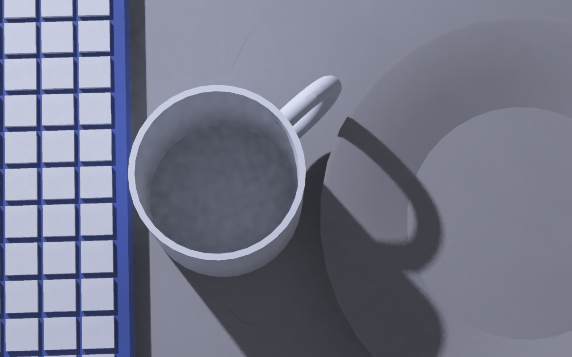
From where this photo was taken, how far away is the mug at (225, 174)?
79.2 cm
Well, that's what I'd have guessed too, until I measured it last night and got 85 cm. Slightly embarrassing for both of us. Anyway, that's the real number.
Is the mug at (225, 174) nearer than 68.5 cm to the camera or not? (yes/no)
no
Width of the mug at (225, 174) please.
8.6 cm
